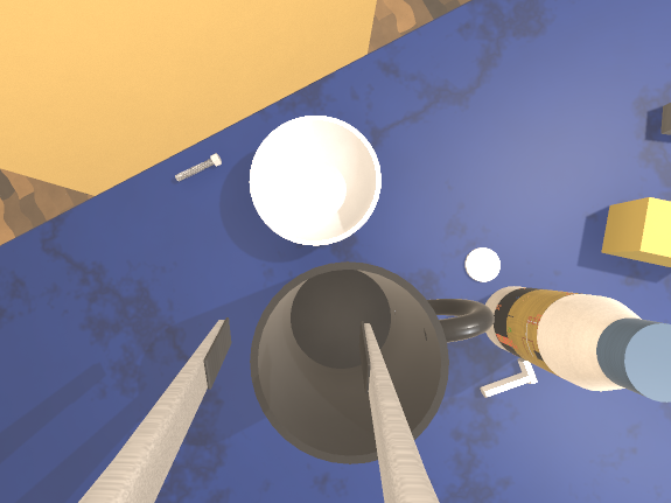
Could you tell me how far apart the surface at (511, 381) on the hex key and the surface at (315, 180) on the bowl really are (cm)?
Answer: 19.1 centimetres
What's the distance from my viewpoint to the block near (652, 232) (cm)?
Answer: 20.3 centimetres
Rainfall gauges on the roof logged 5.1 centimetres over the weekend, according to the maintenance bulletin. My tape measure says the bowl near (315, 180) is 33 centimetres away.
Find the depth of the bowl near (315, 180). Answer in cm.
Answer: 33 centimetres
